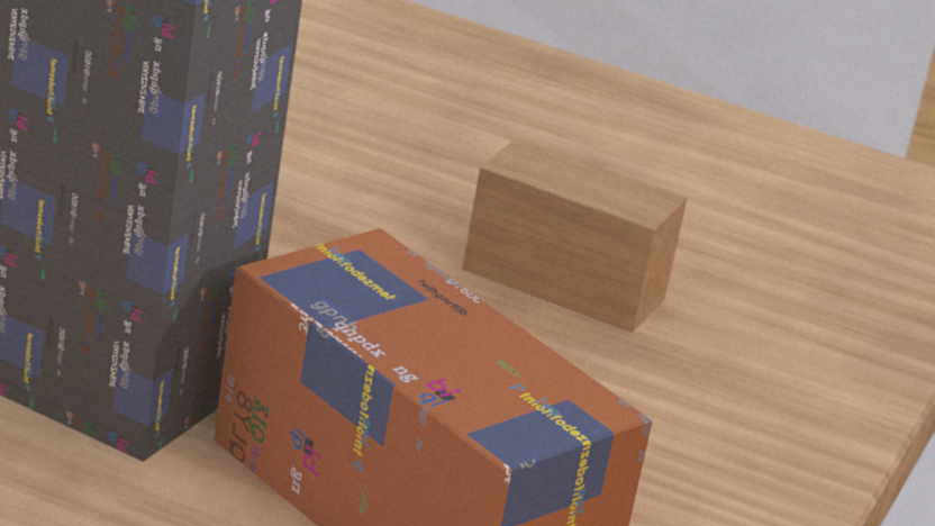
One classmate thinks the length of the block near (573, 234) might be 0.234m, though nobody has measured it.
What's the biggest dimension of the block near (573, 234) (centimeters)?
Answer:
I'd say 7.9 cm.
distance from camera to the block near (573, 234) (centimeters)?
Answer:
Its depth is about 106.1 cm.
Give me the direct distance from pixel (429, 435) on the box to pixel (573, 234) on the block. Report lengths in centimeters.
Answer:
Around 21.1 cm, point to point.
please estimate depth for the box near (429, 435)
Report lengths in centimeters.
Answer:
The box near (429, 435) sits about 87.1 cm away.
